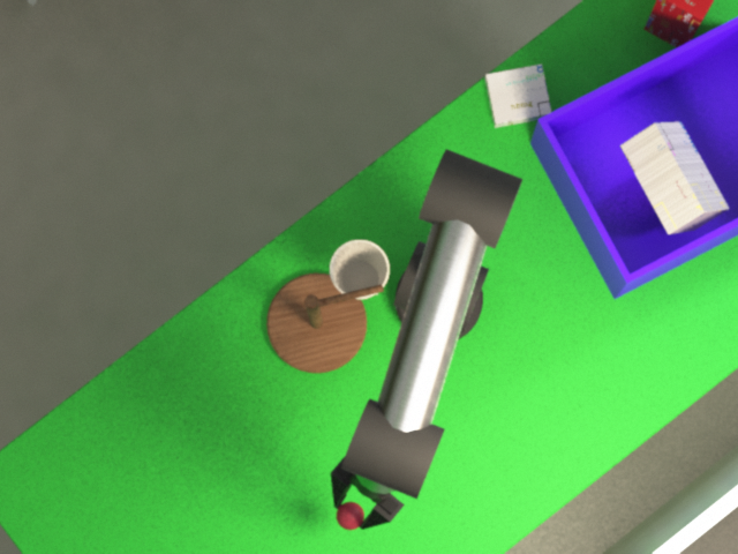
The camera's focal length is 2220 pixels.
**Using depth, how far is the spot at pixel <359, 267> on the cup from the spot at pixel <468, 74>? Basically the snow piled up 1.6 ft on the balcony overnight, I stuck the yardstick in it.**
Around 2.9 ft

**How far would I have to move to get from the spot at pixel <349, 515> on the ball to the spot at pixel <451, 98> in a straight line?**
Around 3.5 ft

